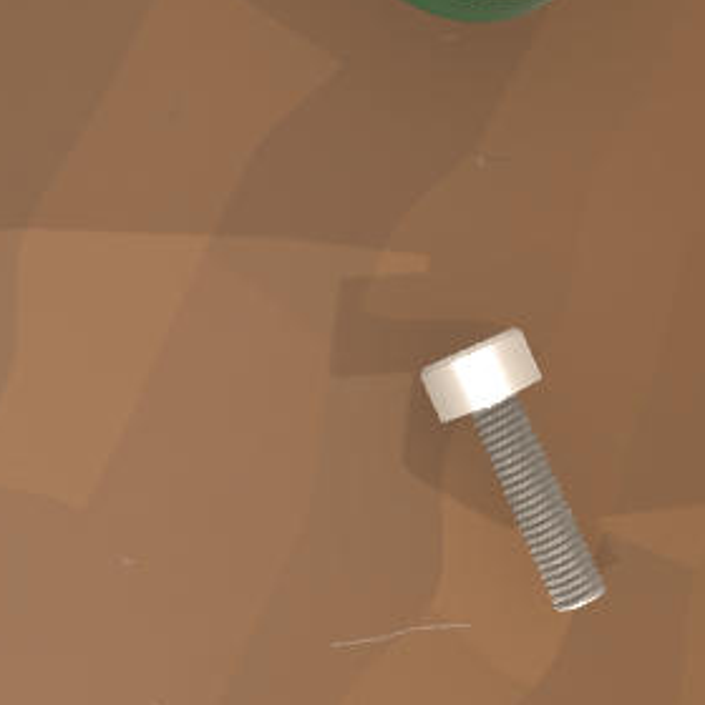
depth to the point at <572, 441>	11 in
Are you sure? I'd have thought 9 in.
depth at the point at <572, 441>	11 in
